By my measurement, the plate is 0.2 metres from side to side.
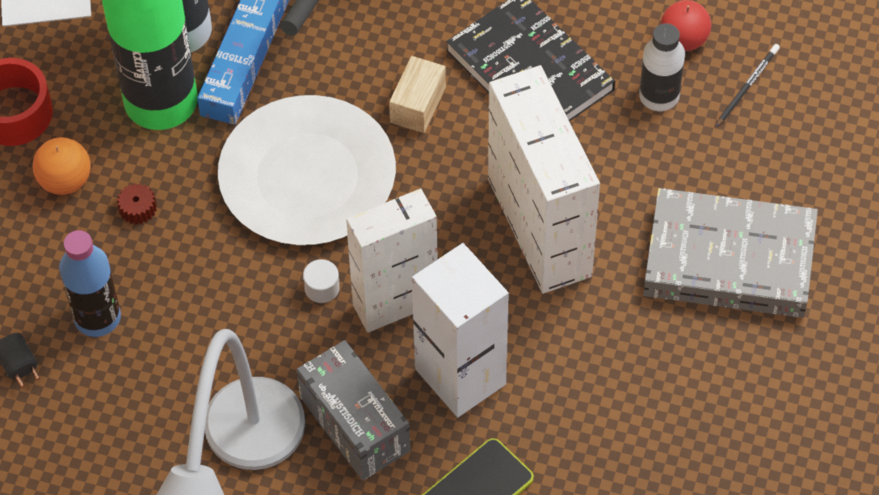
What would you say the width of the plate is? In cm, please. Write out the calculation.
Actual size ≈ 20.0 cm (your figure)
So the width is 20.0 cm.
